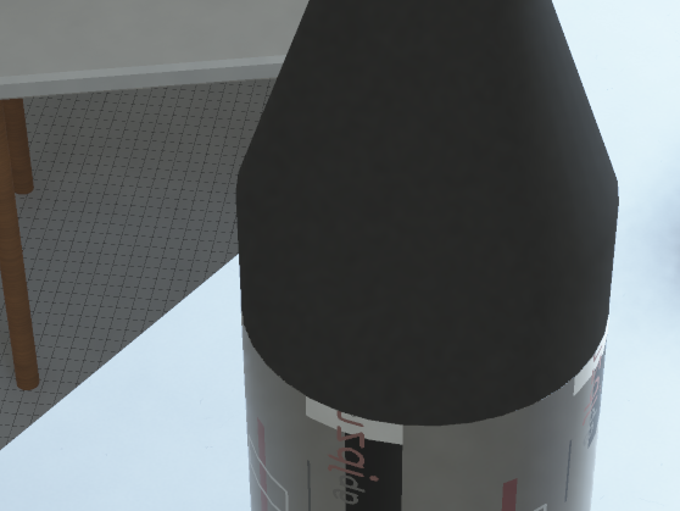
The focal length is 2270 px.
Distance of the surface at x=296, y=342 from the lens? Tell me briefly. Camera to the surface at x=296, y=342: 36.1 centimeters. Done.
The camera is 36.1 centimeters from the surface at x=296, y=342.

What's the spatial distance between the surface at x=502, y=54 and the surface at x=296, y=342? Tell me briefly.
I get 5.9 centimeters.

